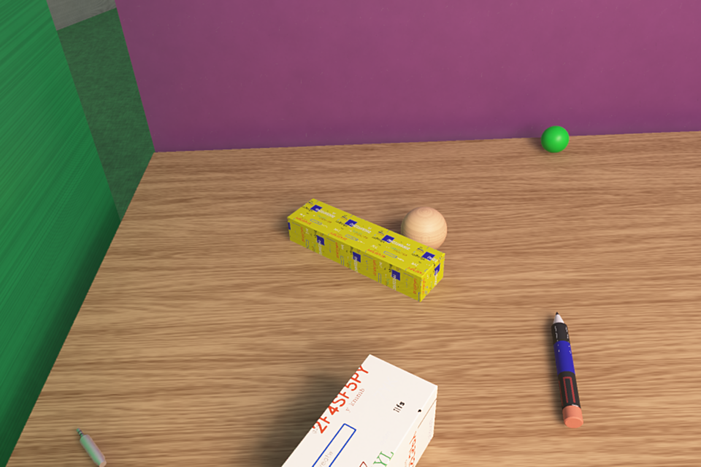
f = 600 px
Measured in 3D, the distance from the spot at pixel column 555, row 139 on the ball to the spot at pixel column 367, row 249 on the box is 37.3 centimeters.
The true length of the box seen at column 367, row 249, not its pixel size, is 19.8 centimeters.
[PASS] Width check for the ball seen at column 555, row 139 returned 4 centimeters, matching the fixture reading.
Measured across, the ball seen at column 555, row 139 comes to 4 centimeters.
